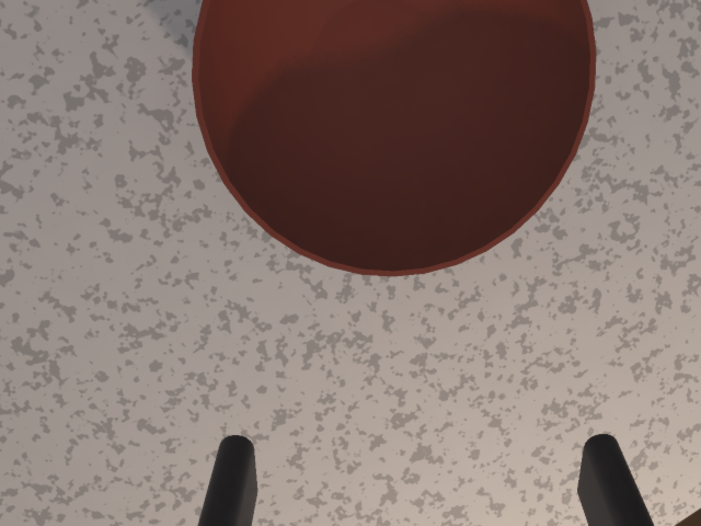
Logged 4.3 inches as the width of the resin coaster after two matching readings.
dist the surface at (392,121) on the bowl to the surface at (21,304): 9 inches.
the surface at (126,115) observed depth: 16 inches.
